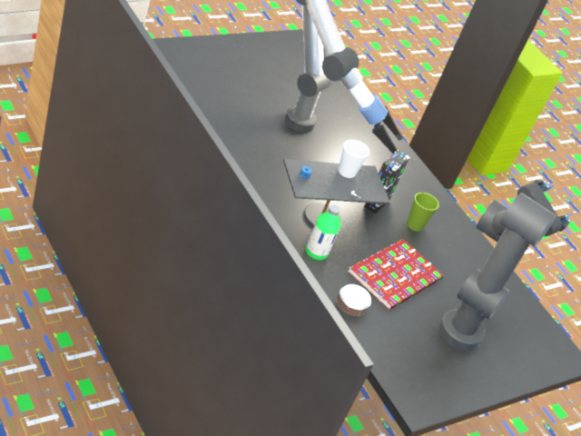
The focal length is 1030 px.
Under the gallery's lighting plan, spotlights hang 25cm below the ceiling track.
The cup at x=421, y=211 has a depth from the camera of 291cm.
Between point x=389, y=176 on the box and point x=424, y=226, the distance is 20cm.
